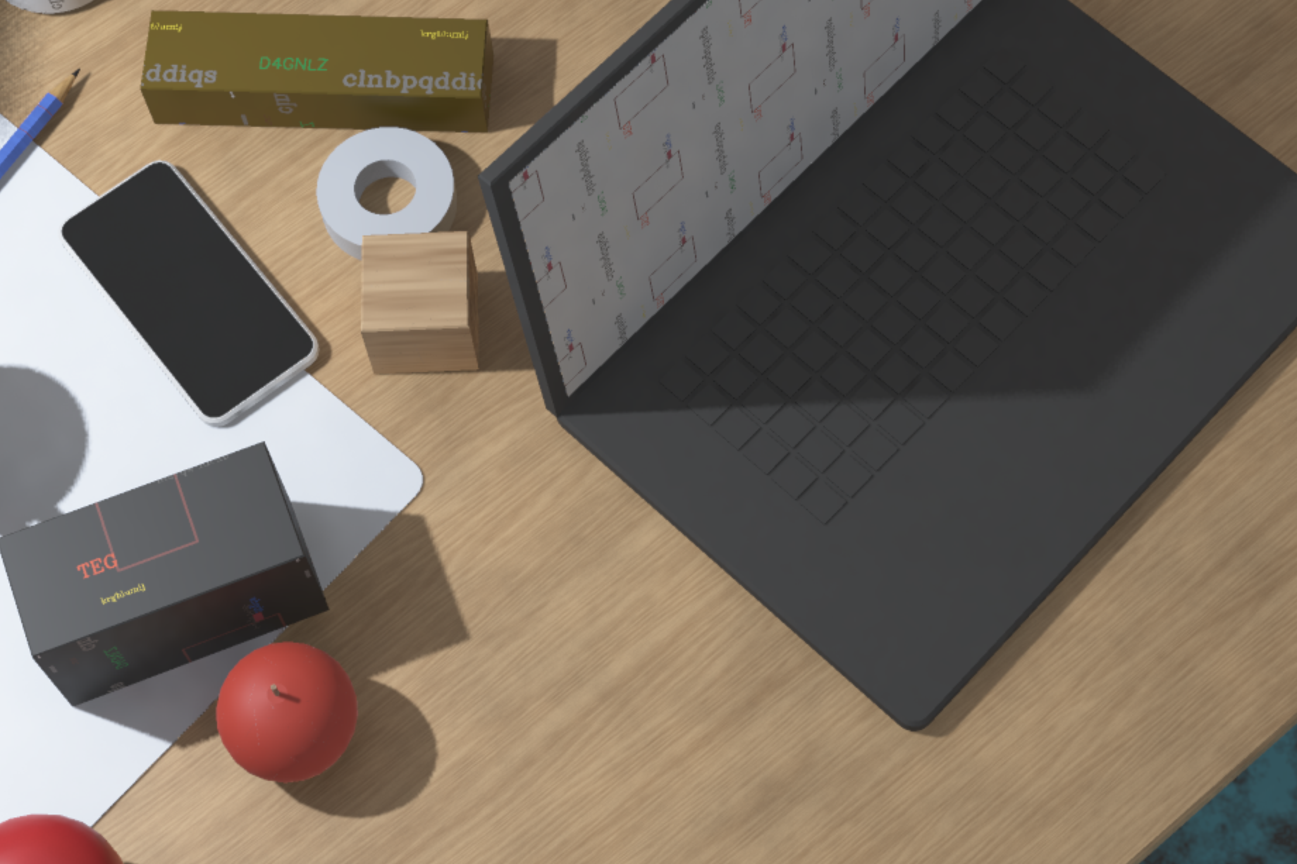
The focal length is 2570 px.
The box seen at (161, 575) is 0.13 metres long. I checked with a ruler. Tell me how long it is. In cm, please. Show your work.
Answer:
Real span ≈ 13.0 cm (as stated)
There's nothing to calculate: the length is 13.0 cm.
